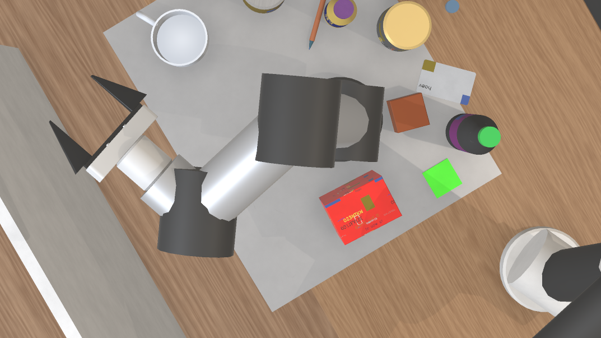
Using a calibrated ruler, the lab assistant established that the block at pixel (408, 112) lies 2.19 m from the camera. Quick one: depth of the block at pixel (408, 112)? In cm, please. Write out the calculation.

Depth = 219.0 cm (your figure)
There's nothing to calculate: the depth is 219.0 cm.
